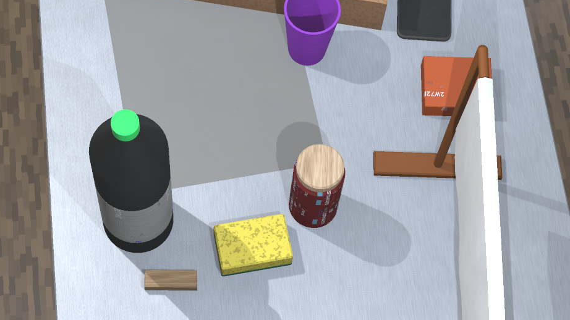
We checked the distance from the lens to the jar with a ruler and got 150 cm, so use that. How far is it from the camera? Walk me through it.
Distance from the camera = 150.0 cm (from the question)
So the depth is 150.0 cm.
